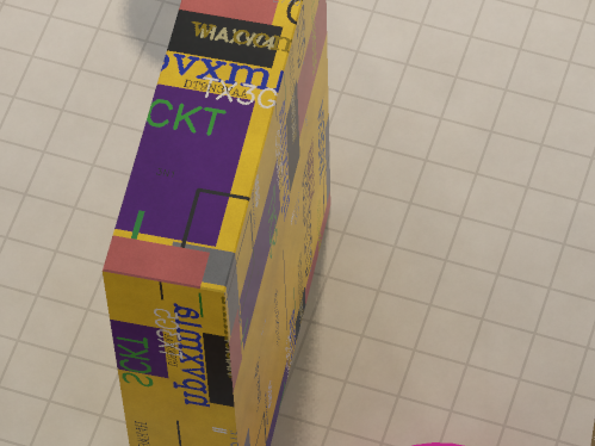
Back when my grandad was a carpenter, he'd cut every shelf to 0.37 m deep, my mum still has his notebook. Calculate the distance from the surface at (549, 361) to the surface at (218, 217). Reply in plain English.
Just about 0.31 m.
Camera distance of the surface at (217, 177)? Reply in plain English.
The surface at (217, 177) sits about 1.31 m away.
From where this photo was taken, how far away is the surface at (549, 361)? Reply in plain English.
The depth is 1.55 m.
